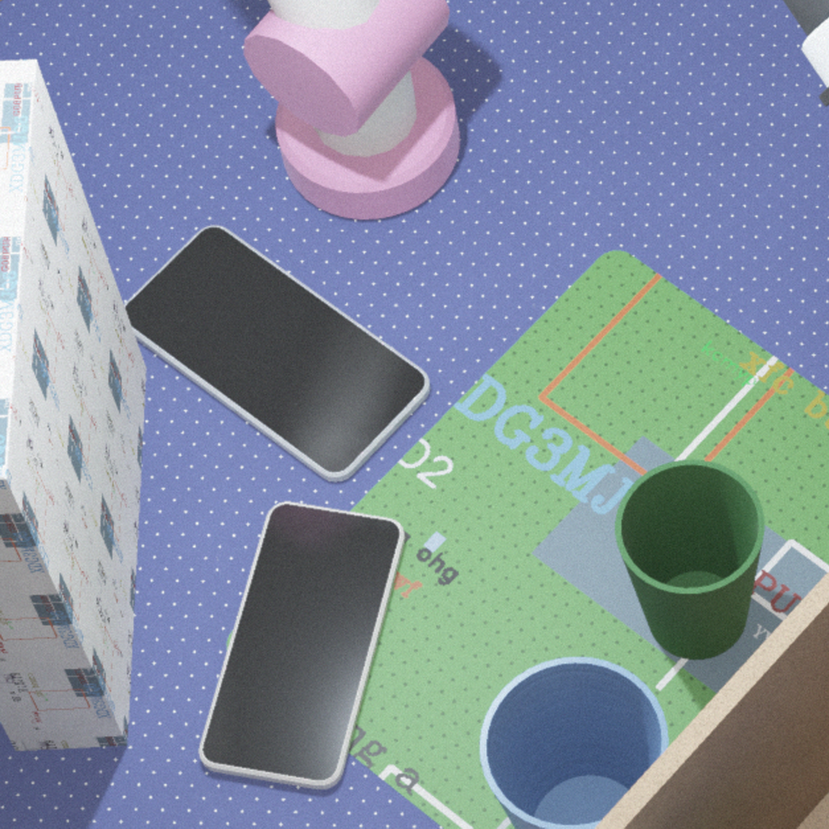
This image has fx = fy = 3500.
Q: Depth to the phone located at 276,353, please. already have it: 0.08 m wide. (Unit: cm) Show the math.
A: Physical size = 8.0 cm (your figure)
Opposite edges: (232, 408), (316, 295)
Size in the image = sqrt((316 - 232)^2 + (408 - 295)^2) = 141 px
Depth = focal length * physical size / size in the image = 3500 * 8.0 / 141 = 198.6 cm
